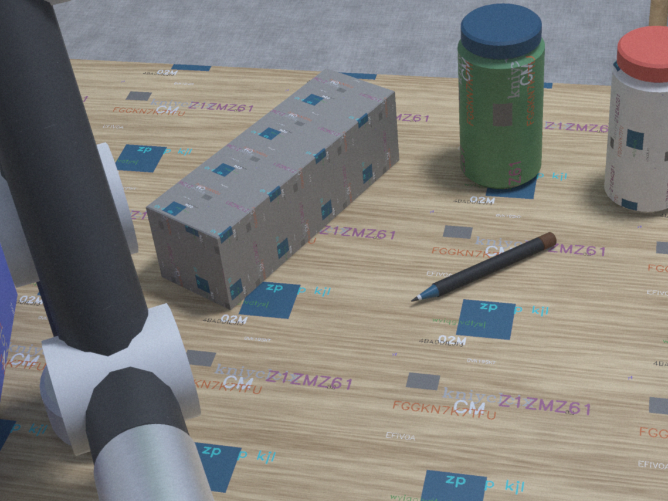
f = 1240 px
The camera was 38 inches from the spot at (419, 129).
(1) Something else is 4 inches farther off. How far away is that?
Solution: 42 inches
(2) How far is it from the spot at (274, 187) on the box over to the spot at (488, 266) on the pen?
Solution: approximately 6 inches
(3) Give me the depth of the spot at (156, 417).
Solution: approximately 23.4 inches
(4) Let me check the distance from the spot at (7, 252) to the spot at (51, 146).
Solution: approximately 2.7 inches
